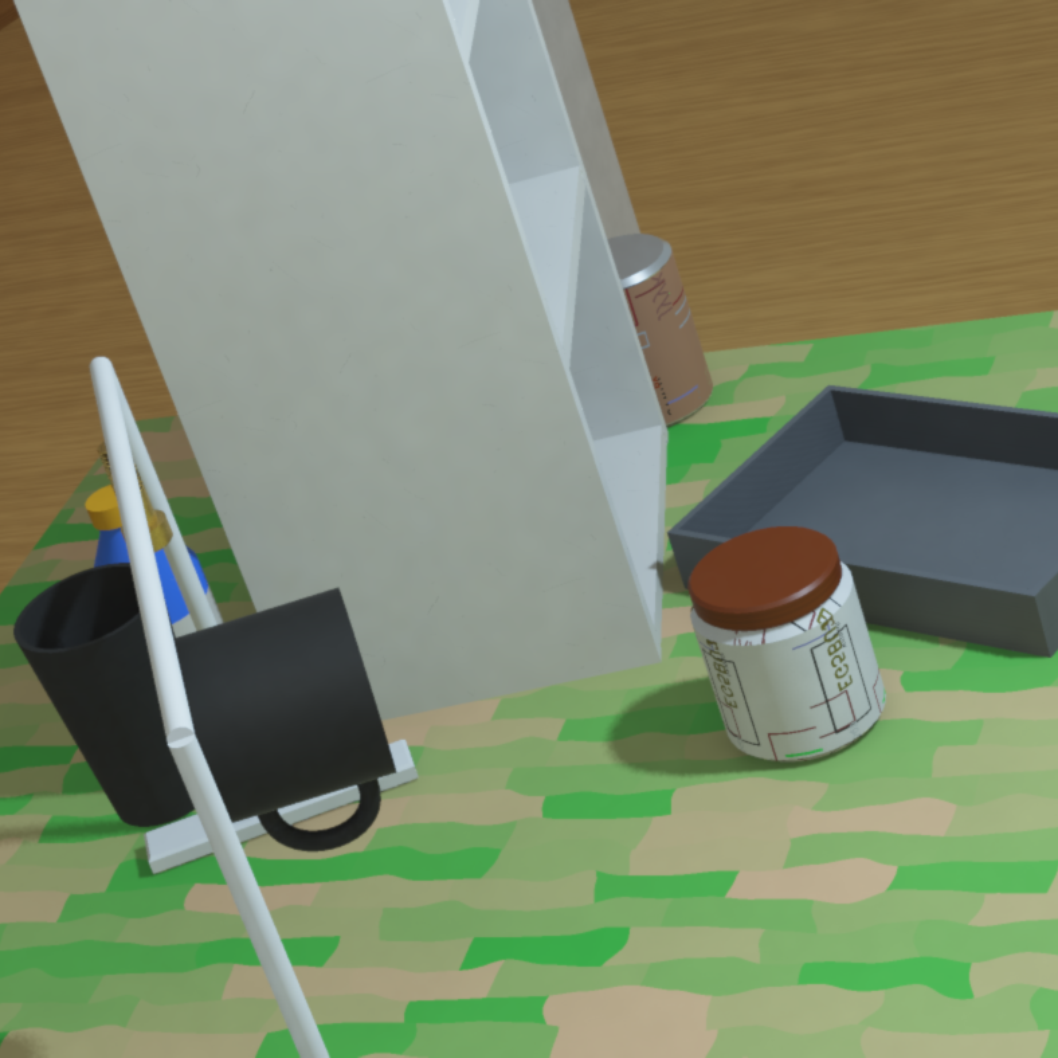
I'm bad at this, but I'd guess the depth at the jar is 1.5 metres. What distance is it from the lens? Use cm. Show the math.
True span ≈ 8.4 cm
Opposite edges: (706, 667), (863, 621)
Apparent span = √((863 − 706)² + (667 − 621)²) = 164 px
Focal length ≈ 3110 px
Distance = focal length × true span / apparent span = 3110 × 8.4 / 164 = 159.3 cm
